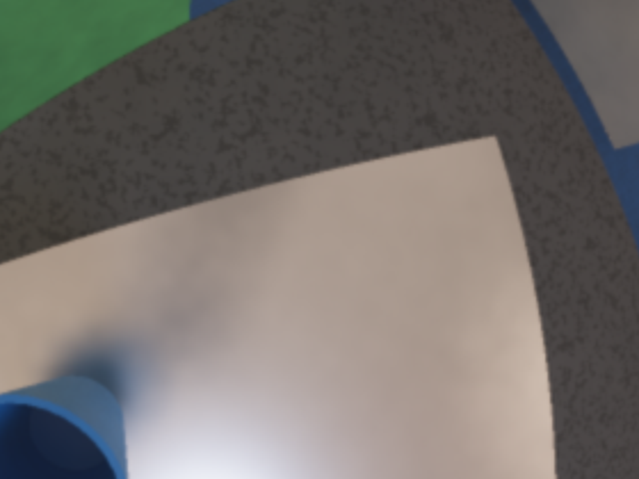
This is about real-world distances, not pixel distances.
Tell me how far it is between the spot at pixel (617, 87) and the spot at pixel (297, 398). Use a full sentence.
The spot at pixel (617, 87) and the spot at pixel (297, 398) are 1493 millimetres apart.

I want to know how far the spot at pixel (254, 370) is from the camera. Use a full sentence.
The spot at pixel (254, 370) is at a depth of 274 millimetres.

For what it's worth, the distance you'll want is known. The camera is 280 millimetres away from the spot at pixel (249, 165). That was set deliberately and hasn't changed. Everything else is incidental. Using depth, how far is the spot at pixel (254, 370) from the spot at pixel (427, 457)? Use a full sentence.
The spot at pixel (254, 370) and the spot at pixel (427, 457) are 124 millimetres apart.

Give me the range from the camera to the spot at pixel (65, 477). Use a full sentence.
The spot at pixel (65, 477) sits 222 millimetres from the camera.

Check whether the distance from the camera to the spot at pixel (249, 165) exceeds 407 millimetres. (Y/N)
N

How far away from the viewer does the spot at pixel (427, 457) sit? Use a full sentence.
The distance between the lens and the spot at pixel (427, 457) is 295 millimetres.

